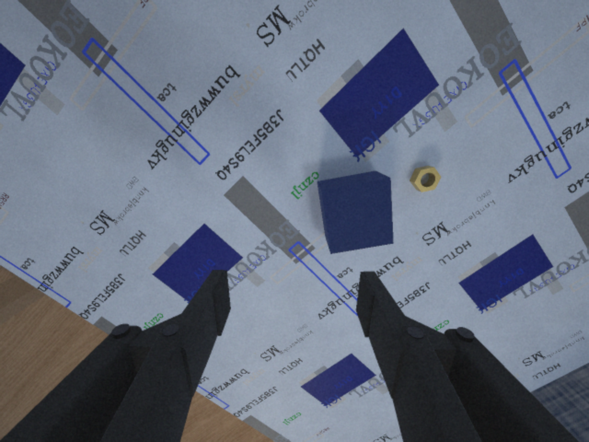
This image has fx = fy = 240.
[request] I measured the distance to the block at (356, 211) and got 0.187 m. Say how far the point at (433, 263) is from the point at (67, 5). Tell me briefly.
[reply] 0.36 m
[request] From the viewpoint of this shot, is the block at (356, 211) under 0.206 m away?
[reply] Yes
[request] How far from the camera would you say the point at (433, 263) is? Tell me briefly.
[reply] Depth: 0.243 m.
